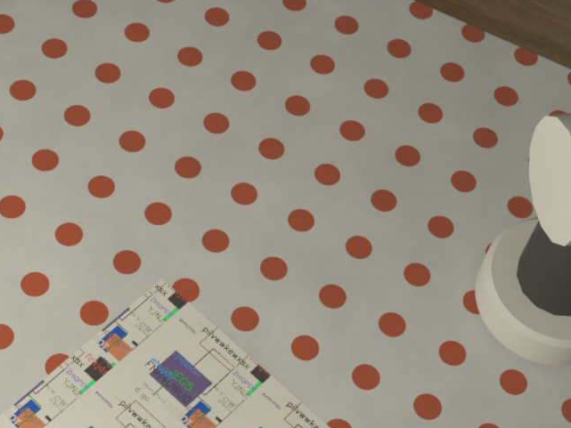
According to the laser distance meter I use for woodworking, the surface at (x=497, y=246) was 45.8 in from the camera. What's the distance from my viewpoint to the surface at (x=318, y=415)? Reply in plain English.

It's 43.6 in away.

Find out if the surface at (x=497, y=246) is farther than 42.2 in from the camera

yes

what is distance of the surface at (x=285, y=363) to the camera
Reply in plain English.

The depth is 44.4 in.

